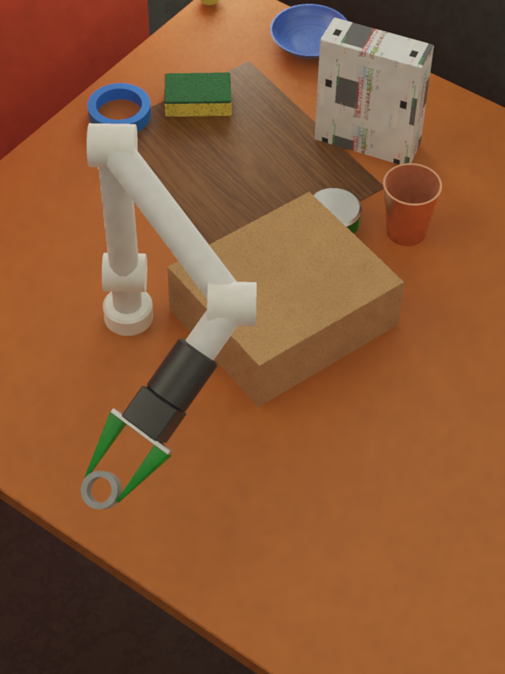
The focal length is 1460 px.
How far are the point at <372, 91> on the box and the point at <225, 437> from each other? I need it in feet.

2

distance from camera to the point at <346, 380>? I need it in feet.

6.8

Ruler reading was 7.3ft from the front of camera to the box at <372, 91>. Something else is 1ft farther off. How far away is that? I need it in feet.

8.3

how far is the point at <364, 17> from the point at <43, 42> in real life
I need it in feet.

2

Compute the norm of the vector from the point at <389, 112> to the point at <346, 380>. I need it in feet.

1.5

